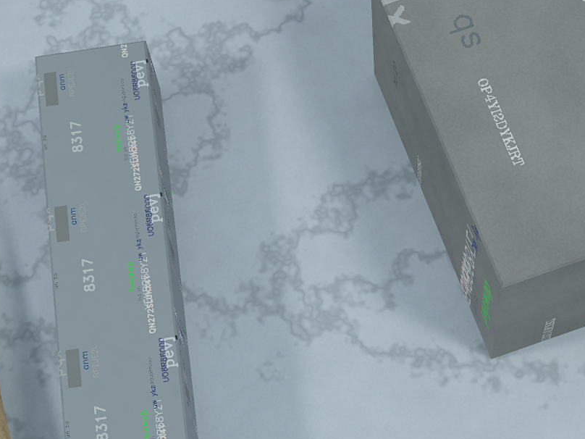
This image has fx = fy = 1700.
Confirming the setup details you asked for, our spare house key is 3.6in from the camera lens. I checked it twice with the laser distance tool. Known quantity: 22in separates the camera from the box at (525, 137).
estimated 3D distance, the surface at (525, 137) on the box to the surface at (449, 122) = 1in
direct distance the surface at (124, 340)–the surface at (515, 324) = 5.3in
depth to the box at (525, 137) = 22in
